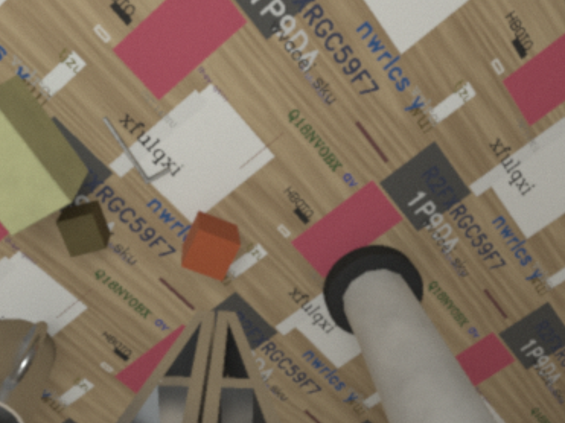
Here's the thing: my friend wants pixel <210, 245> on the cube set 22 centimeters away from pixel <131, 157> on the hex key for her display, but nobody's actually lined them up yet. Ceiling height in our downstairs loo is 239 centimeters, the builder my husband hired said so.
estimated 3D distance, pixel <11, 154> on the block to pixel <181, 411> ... 29 centimeters.
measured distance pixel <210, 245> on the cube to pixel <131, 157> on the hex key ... 10 centimeters.
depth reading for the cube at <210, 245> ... 42 centimeters.
